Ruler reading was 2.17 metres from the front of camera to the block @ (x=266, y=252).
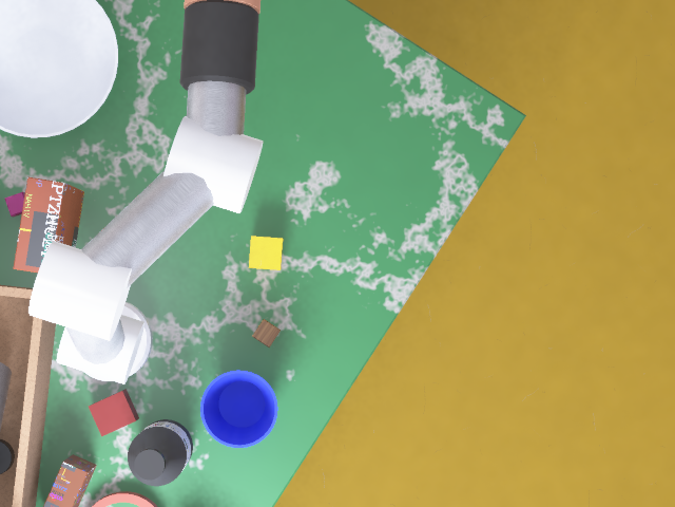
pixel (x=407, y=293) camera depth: 2.21 metres
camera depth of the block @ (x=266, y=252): 2.17 metres
